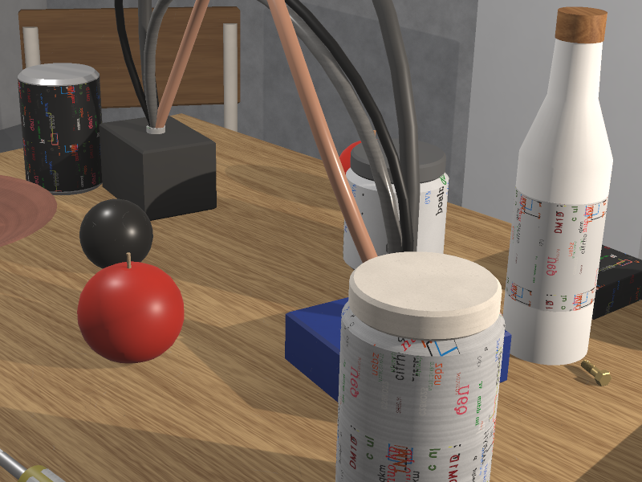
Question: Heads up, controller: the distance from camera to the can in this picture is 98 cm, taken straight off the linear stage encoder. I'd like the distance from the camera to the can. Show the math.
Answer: Distance from the camera = 98.0 cm (as stated)
There's nothing to calculate: the depth is 98.0 cm.
